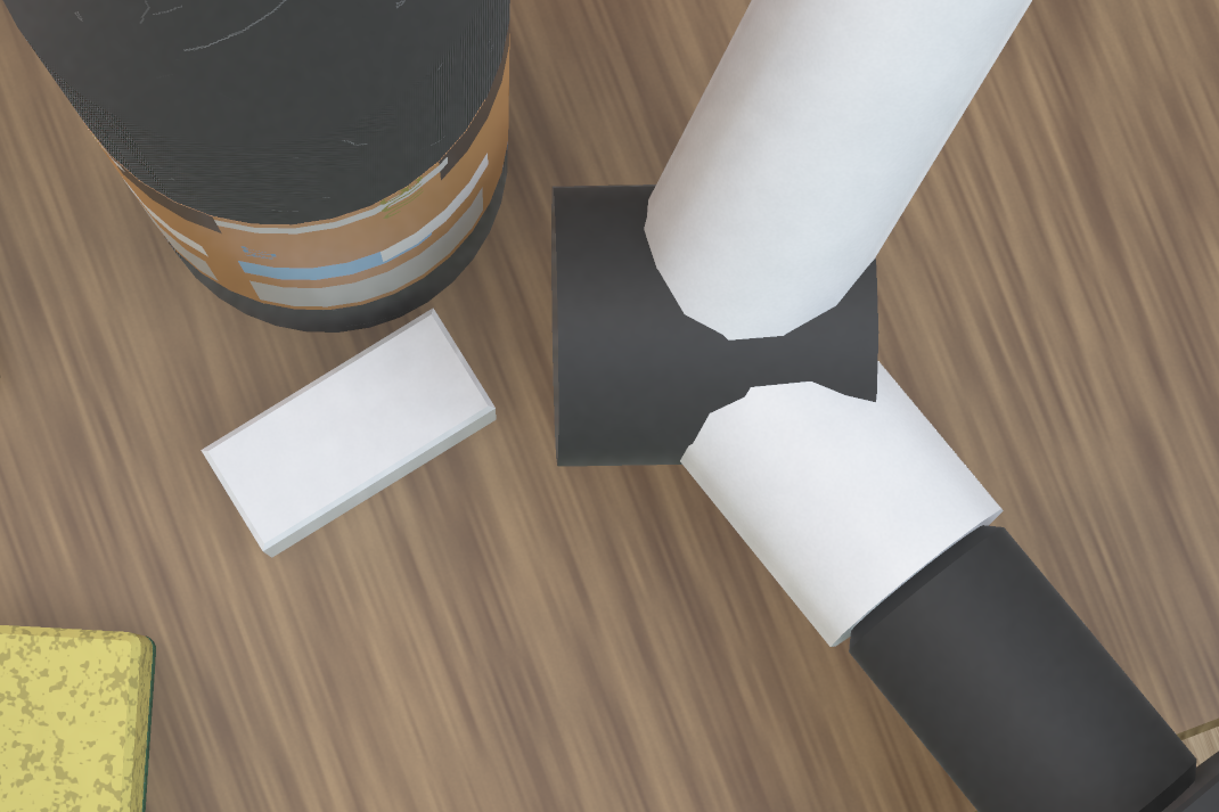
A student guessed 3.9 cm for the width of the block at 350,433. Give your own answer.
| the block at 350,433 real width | 3 cm. |
